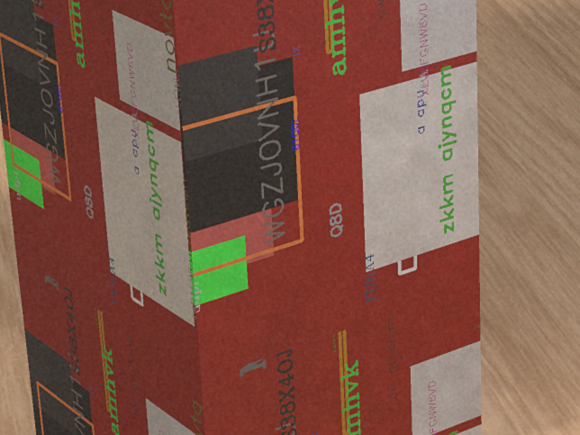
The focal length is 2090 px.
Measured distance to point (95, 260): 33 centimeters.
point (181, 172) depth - 30 centimeters.
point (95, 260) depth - 33 centimeters.
